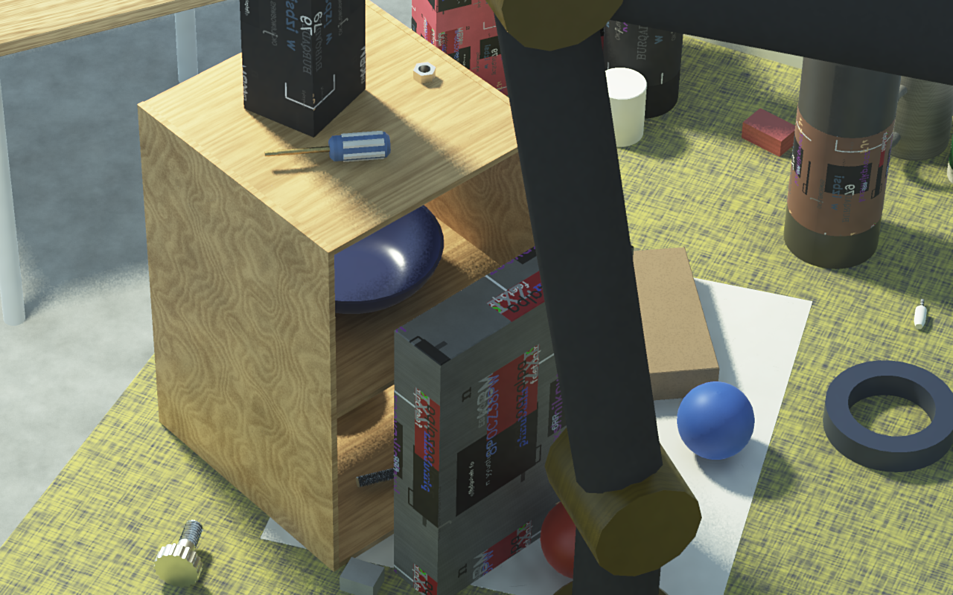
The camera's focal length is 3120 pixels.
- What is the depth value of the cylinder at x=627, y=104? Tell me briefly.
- 2.96 metres from the camera.
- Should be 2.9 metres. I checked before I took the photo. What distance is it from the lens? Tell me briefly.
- You said it's 2.9 metres.
